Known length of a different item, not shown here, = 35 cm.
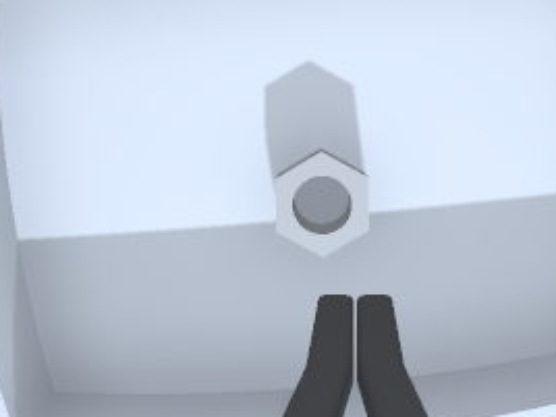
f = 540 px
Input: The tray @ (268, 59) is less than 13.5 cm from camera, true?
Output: No.
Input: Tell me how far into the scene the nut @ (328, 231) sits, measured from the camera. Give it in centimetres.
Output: 18.9 cm.
